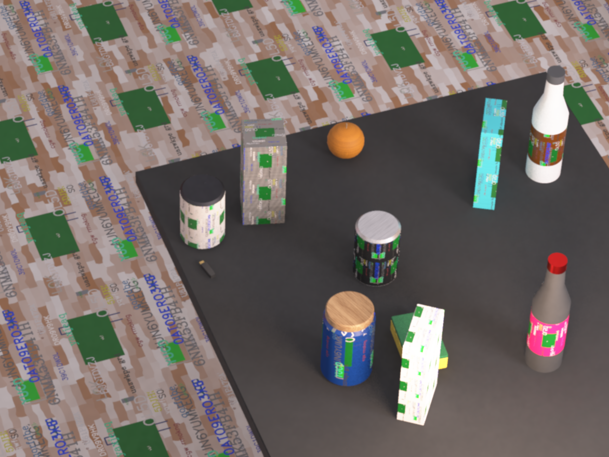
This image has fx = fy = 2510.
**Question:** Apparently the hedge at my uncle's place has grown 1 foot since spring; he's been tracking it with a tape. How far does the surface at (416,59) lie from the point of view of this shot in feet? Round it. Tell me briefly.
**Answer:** The surface at (416,59) sits about 18 feet away.

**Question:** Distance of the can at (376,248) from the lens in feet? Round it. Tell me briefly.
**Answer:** Looks like 13 feet.

